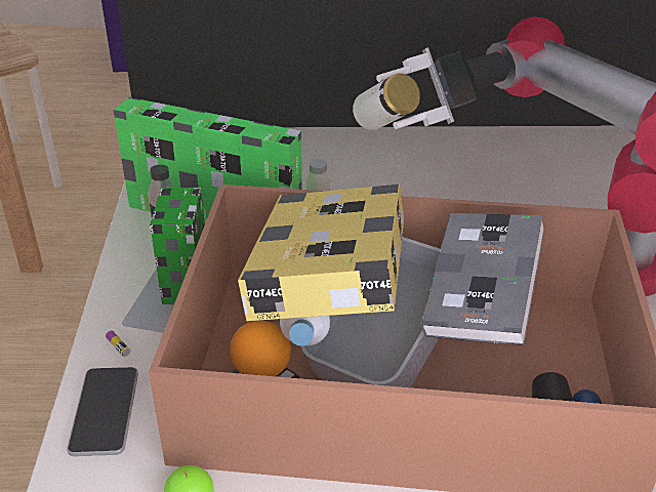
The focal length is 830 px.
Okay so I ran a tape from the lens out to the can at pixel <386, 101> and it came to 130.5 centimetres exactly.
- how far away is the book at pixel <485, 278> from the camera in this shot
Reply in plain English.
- It's 109.5 centimetres away.
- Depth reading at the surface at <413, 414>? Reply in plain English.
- The depth is 95.7 centimetres.
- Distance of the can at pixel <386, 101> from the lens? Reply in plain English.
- From what you told me, 130.5 centimetres.
